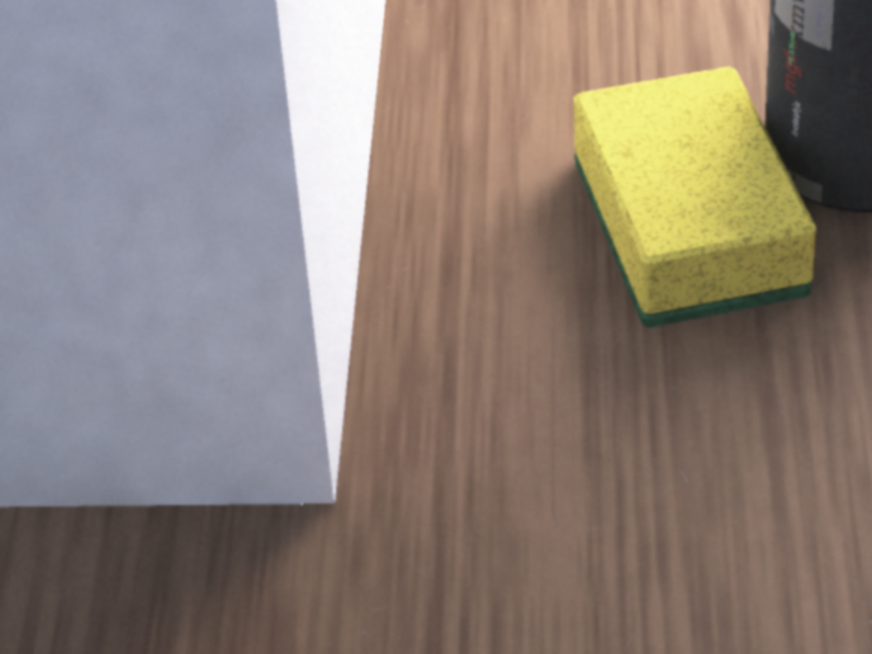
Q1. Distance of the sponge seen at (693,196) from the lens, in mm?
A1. 924 mm

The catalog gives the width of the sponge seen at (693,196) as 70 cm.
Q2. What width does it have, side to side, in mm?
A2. Roughly 70 mm. The 70 cm figure must have the wrong number or unit.

